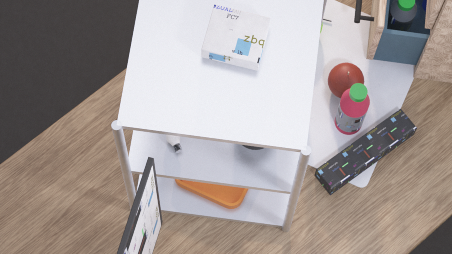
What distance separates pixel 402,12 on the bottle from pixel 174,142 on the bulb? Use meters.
About 0.52 m
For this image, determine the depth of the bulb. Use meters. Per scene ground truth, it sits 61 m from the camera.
That 61 m doesn't fit this picture. I'd estimate 1.78 m.
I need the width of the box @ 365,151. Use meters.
About 0.05 m
